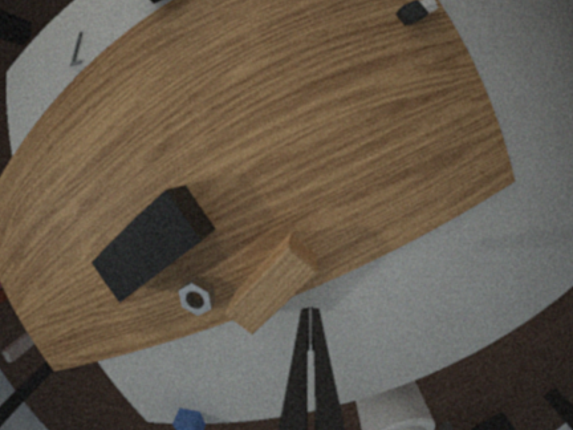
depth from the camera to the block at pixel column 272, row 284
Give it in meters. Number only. 0.166
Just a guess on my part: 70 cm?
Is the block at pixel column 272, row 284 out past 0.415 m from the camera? No
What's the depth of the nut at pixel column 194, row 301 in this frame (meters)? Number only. 0.206
